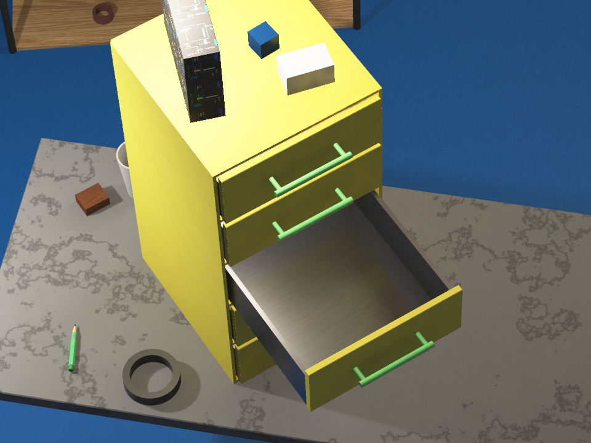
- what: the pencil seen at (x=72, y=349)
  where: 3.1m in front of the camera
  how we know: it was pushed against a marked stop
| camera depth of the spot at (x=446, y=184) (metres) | 3.78 |
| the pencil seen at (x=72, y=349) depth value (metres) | 3.1 |
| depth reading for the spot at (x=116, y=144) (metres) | 3.84 |
